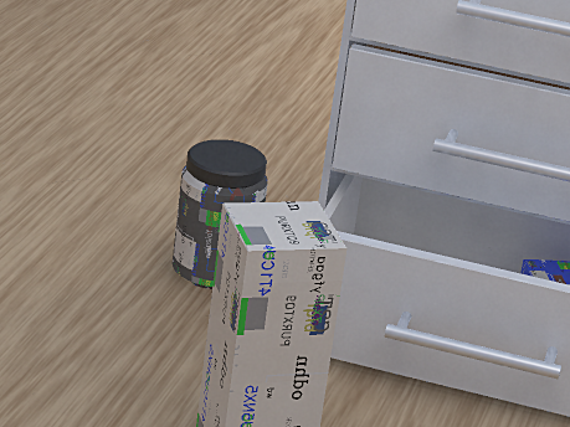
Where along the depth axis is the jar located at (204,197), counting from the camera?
5.2ft

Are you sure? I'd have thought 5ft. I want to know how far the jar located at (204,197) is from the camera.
5.2ft

